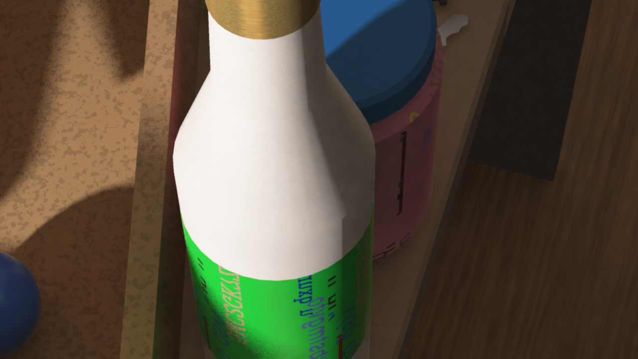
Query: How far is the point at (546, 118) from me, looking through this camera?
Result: That's 1539 millimetres.
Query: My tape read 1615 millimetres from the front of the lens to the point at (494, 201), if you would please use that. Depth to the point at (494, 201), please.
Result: From what you told me, 1615 millimetres.
